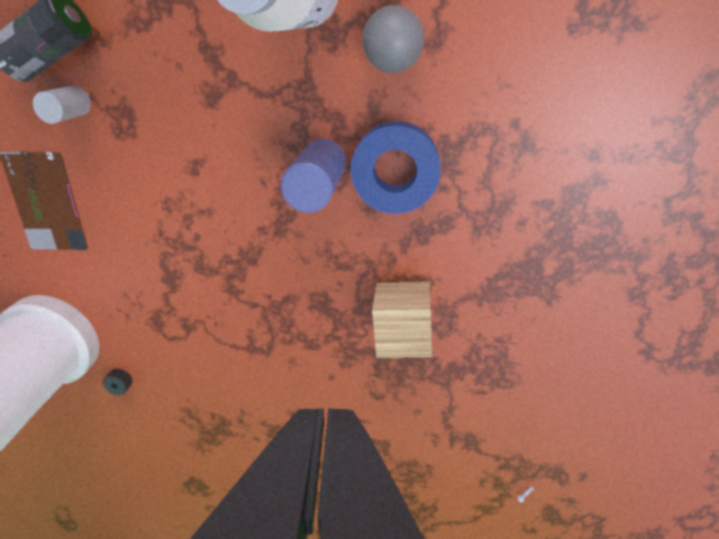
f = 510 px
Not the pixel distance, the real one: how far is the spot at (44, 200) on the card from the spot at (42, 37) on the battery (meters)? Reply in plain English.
Straight-line distance, the spot at (44, 200) on the card to the spot at (42, 37) on the battery: 0.142 metres.

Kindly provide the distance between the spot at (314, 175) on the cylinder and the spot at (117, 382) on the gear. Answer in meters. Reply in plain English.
Straight-line distance, the spot at (314, 175) on the cylinder to the spot at (117, 382) on the gear: 0.318 metres.

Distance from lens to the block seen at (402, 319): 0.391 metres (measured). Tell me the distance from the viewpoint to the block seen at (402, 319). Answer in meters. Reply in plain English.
The camera is separated from the block seen at (402, 319) by 0.391 metres.

